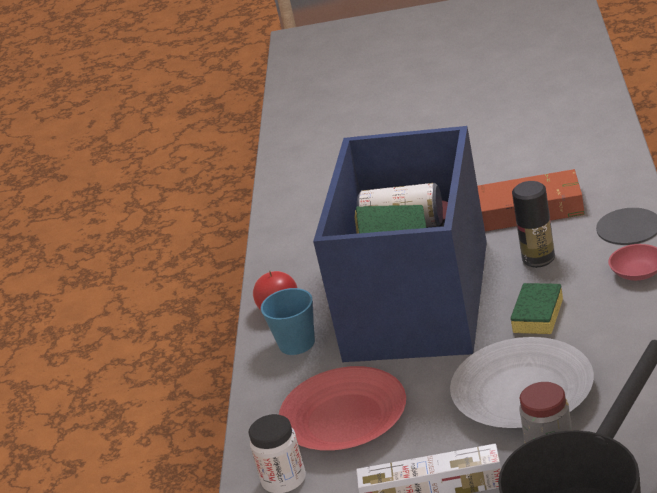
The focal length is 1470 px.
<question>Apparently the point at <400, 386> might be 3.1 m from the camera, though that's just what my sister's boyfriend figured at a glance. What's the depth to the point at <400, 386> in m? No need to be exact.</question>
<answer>2.1 m</answer>
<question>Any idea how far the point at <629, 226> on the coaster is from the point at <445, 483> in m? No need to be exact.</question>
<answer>0.7 m</answer>
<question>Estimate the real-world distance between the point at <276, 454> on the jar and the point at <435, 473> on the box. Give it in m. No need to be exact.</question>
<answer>0.2 m</answer>
